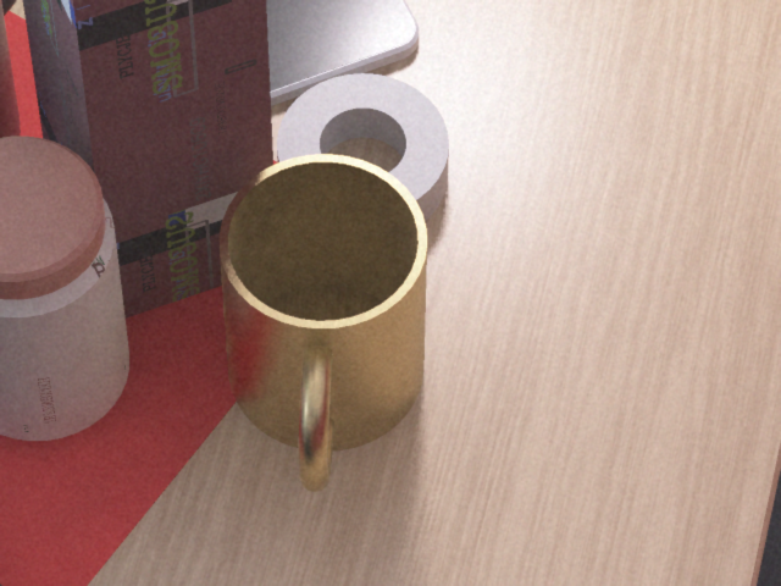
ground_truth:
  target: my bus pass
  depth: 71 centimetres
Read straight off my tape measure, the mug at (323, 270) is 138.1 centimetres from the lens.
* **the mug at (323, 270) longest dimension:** 13.2 centimetres
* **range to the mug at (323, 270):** 138.1 centimetres
